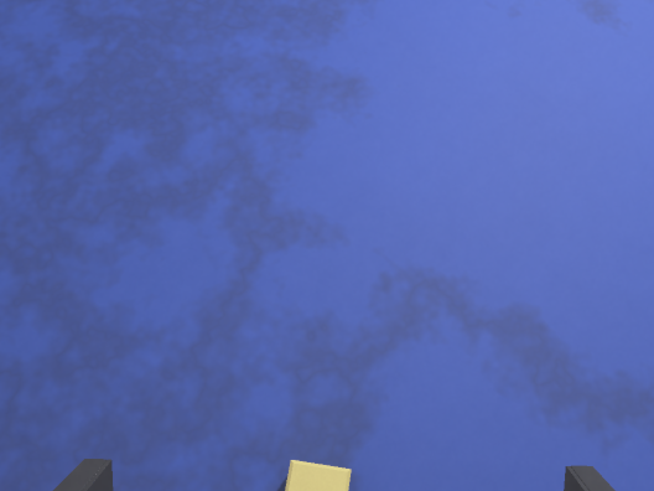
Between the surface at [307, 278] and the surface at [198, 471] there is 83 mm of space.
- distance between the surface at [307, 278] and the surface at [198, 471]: 83 mm
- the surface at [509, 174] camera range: 273 mm
